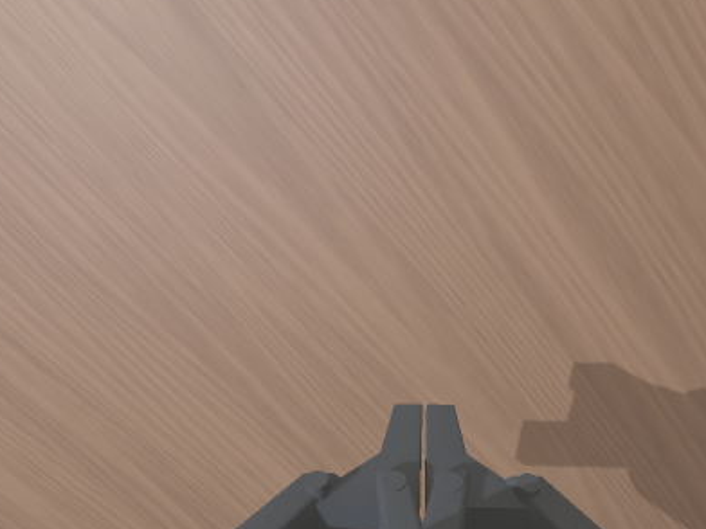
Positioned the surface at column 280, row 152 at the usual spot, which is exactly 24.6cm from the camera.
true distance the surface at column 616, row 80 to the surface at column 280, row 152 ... 15.4cm
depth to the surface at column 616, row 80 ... 21.1cm
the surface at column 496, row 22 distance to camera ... 21.4cm
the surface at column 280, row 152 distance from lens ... 24.6cm
